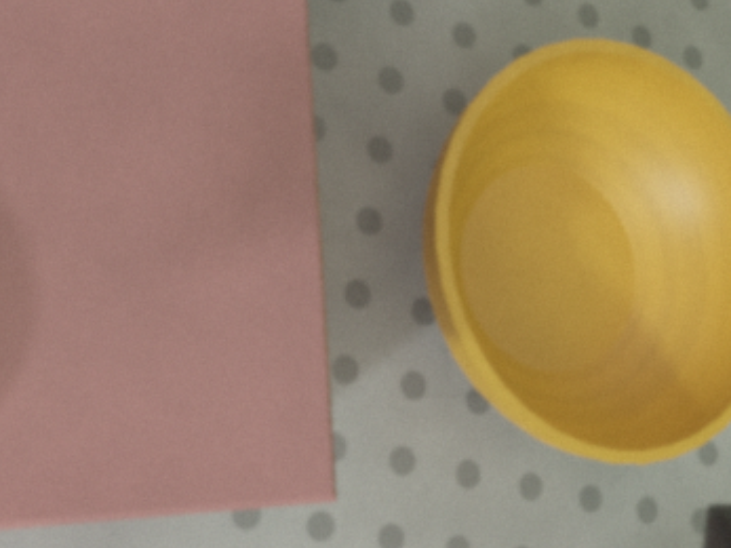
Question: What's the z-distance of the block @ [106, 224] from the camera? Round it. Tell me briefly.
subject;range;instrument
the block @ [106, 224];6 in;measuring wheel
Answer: The depth is 6 in.

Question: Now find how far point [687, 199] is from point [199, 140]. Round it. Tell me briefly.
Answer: Straight line: 5 in.

